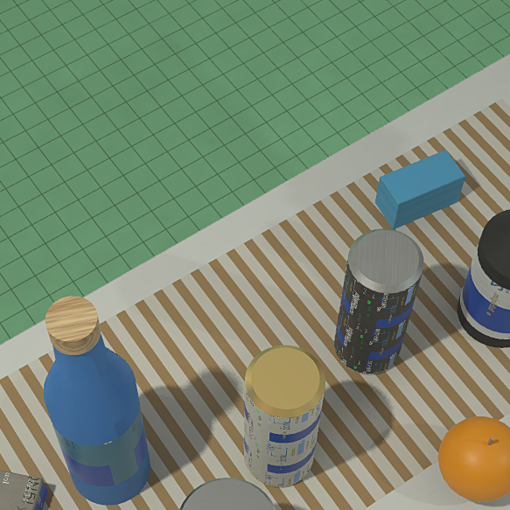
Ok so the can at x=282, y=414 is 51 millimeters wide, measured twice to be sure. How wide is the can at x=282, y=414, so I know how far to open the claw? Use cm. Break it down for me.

Real span ≈ 5.1 cm (your figure)
There's nothing to calculate: the width is 5.1 cm.
